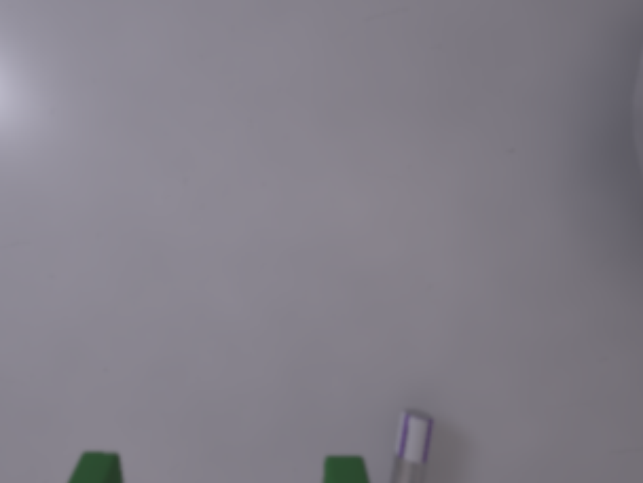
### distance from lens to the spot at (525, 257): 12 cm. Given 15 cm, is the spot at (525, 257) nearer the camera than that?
yes

